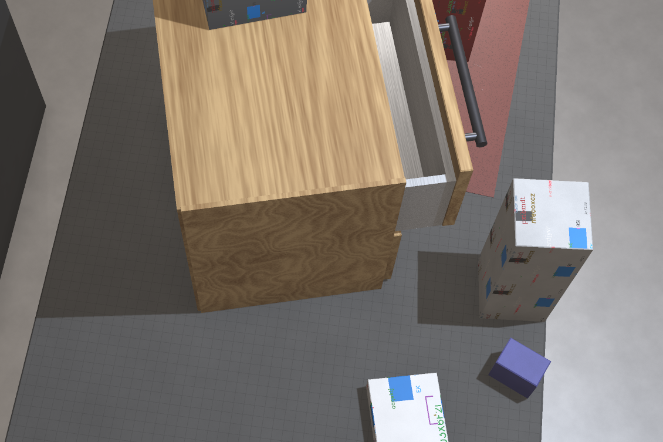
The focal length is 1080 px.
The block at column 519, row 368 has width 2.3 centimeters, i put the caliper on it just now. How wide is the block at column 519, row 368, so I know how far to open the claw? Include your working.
True size = 2.3 cm, as given
There's nothing to calculate: the width is 2.3 cm.
